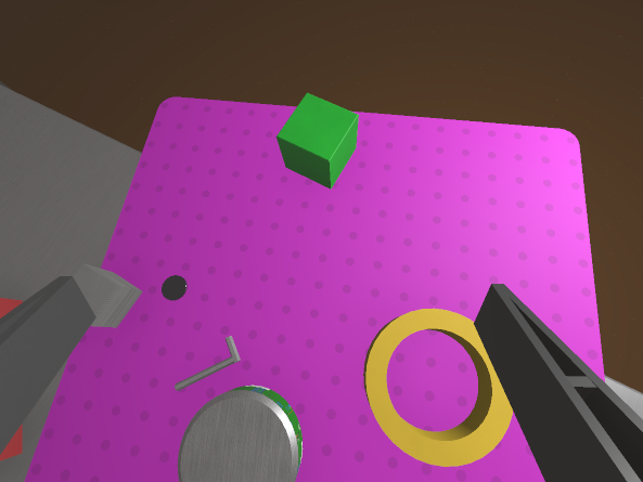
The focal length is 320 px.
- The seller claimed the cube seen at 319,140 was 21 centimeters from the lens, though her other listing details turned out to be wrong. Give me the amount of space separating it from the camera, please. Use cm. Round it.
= 27
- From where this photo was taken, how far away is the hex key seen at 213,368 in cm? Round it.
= 26
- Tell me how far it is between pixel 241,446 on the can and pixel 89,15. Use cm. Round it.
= 227
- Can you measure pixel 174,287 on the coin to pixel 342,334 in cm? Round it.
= 16
